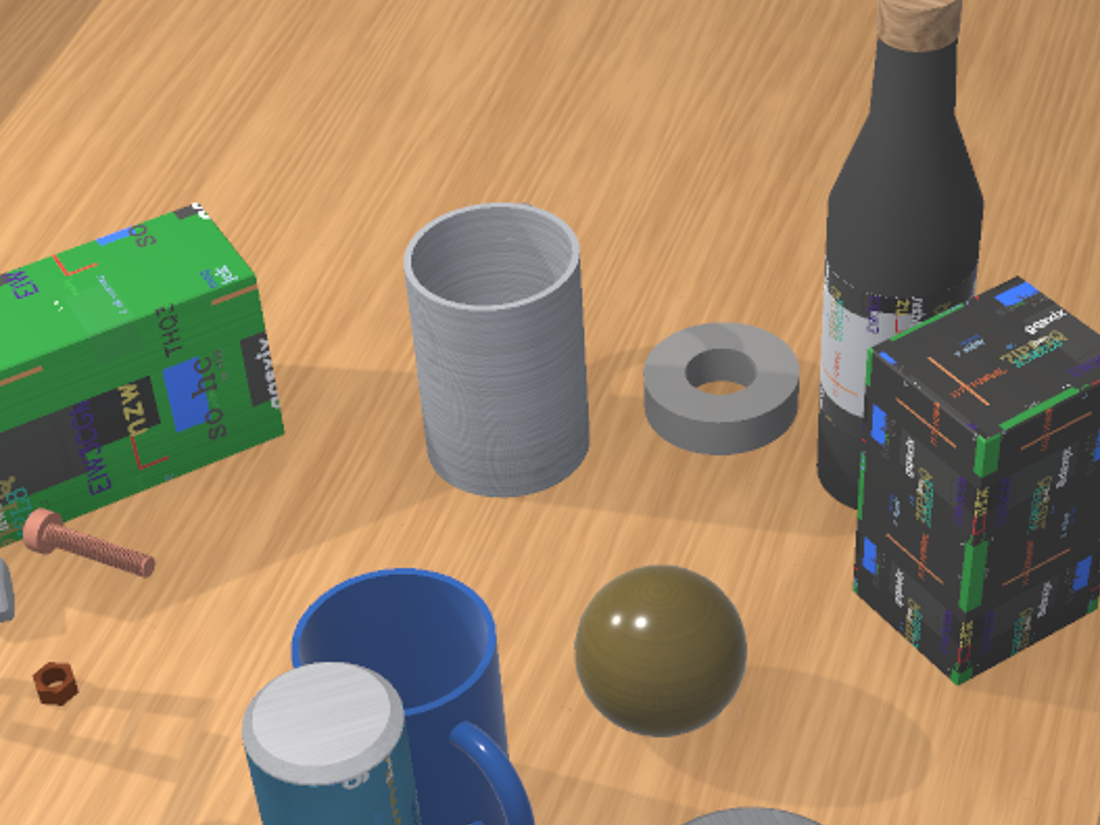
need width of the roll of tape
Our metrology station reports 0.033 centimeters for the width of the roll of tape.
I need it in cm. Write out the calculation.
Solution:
0.033 centimeters can't be right, so I'll go by the picture.
Depth ≈ 100.1 cm
Edge pixels: (643, 388), (798, 388)
Size in pixels = 798 - 643 = 155 px
Focal length ≈ 2270 px
True size = depth × size in pixels / focal length = 100.1 × 155 / 2270 = 6.8 cm
